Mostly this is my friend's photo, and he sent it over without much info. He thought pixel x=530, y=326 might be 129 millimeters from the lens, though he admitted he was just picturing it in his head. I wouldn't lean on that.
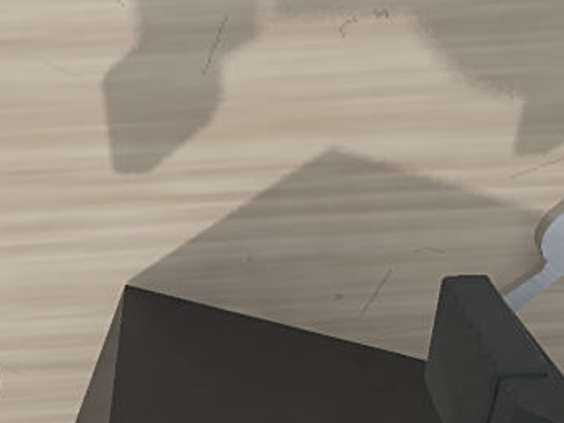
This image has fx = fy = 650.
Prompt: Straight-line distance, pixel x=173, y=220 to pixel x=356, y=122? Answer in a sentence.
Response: Taking depth into account, pixel x=173, y=220 and pixel x=356, y=122 are 48 millimeters apart.

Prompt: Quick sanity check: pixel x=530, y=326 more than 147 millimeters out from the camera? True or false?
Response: true

